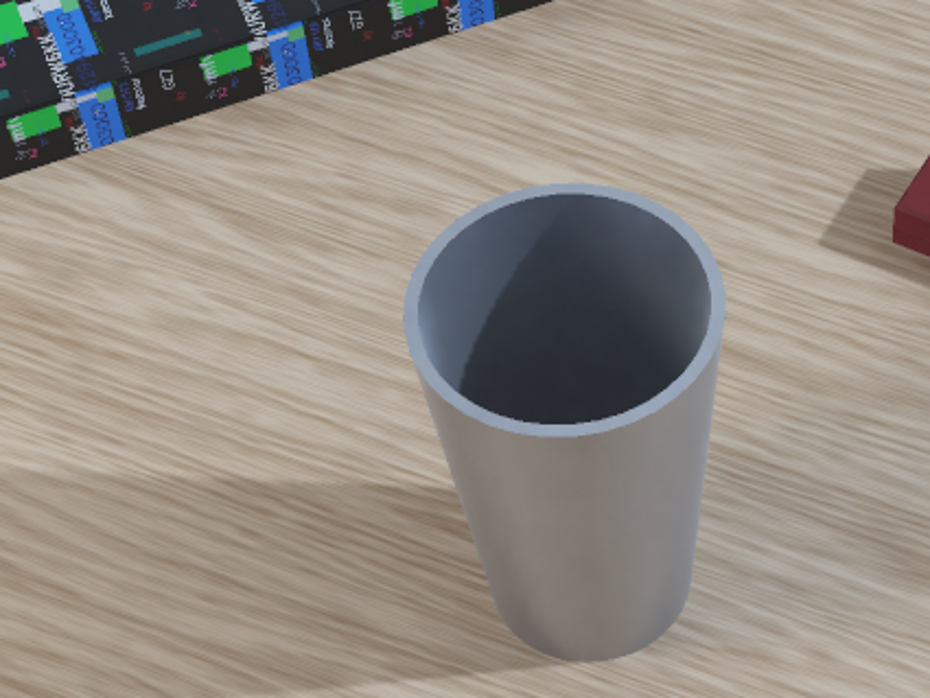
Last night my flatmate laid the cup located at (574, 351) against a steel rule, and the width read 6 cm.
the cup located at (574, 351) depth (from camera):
67 cm
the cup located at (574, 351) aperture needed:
6 cm
